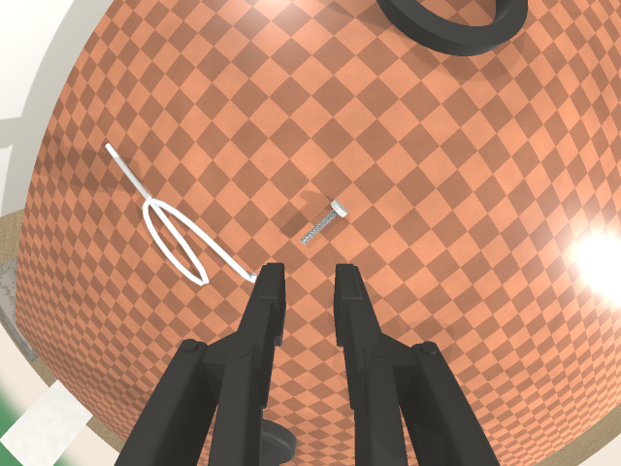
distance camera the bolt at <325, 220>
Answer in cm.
About 18 cm from the camera.
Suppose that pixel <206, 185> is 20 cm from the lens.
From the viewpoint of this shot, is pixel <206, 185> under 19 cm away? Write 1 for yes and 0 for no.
0
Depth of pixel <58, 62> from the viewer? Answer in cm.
The depth is 35 cm.
